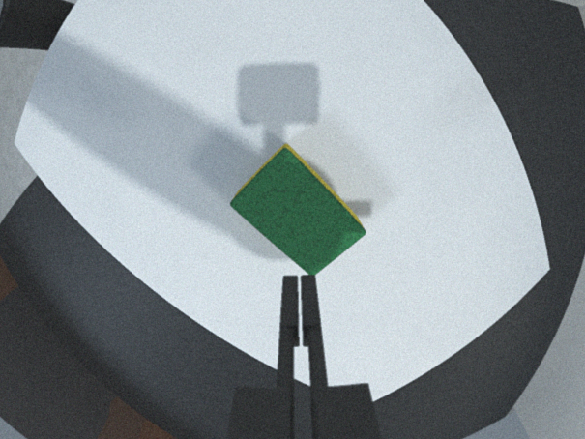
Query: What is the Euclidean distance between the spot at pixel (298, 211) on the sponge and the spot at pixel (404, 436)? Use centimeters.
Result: About 68.6 centimeters
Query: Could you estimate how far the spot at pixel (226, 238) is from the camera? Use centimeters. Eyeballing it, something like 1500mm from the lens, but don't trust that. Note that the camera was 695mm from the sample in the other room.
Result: About 23 centimeters
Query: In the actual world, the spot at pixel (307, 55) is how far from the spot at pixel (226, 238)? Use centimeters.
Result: About 16.8 centimeters
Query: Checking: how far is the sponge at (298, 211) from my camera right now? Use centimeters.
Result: About 18.5 centimeters
